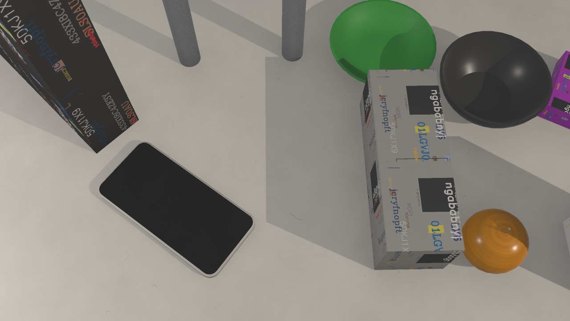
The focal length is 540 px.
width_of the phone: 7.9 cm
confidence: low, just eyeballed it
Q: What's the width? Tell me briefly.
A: Around 7.6 cm across.
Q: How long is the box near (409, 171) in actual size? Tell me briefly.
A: Around 20 cm long.
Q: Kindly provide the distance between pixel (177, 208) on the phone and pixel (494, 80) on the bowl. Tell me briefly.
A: About 38.8 cm, straight-line.
